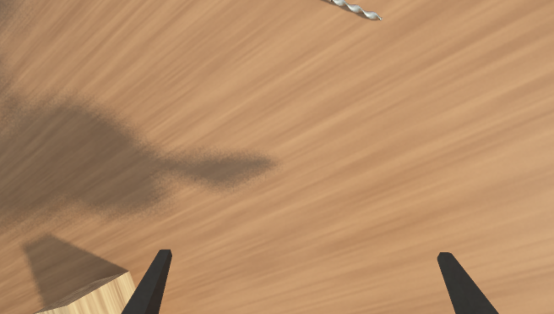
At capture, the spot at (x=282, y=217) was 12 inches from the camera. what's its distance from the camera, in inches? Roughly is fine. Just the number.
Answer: 12
